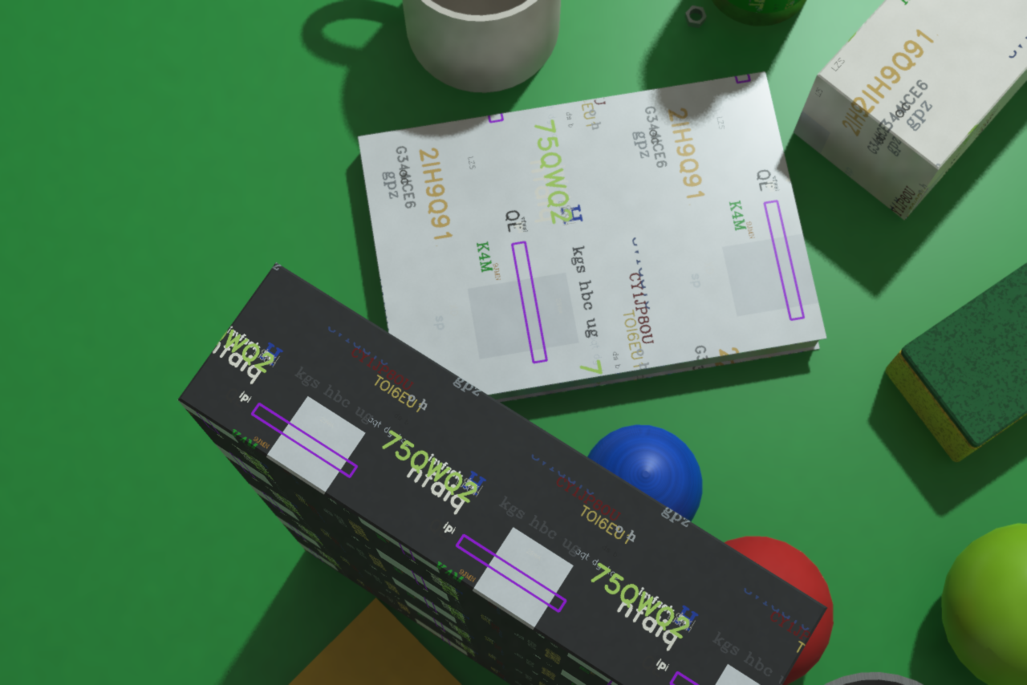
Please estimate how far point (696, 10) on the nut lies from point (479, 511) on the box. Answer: About 45cm
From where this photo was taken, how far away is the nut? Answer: About 86cm
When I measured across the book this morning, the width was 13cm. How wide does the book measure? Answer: 13cm
